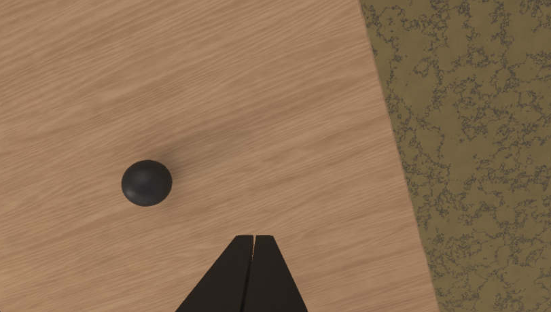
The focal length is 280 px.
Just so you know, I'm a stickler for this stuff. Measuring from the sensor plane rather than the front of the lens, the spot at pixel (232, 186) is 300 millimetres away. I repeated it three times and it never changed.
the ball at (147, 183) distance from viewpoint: 252 millimetres.
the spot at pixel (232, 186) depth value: 300 millimetres.
